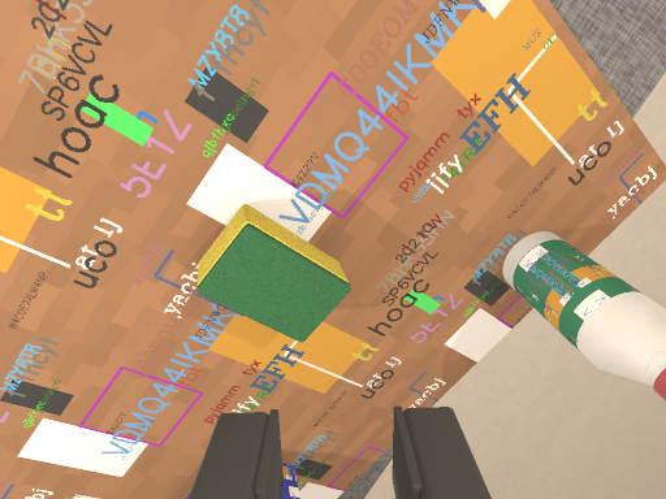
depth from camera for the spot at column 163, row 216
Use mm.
The distance between the lens and the spot at column 163, row 216 is 273 mm.
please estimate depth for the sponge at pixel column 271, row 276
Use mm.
The distance from the camera to the sponge at pixel column 271, row 276 is 271 mm.
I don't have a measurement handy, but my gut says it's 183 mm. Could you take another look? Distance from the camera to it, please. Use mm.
The depth of the sponge at pixel column 271, row 276 is 271 mm.
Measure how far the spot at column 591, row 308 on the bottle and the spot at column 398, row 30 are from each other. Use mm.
Between the spot at column 591, row 308 on the bottle and the spot at column 398, row 30, the distance is 218 mm.
